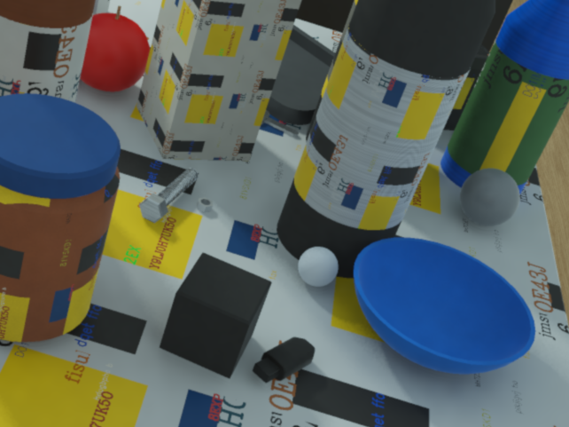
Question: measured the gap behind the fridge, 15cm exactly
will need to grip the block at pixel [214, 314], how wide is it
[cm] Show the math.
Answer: Depth ≈ 53.5 cm
Opposite edges: (174, 297), (253, 331)
Apparent size = √((253 − 174)² + (331 − 297)²) = 86 px
Focal length ≈ 1020 px
Actual size = depth × apparent size ÷ focal length = 53.5 × 86 ÷ 1020 = 4.5 cm
